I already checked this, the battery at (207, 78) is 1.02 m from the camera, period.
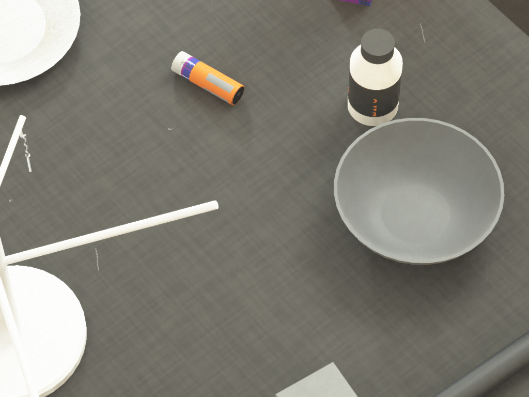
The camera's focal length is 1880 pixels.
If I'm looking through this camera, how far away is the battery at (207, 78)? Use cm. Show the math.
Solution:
Distance ≈ 102.0 cm (from the question)
So the depth is 102.0 cm.
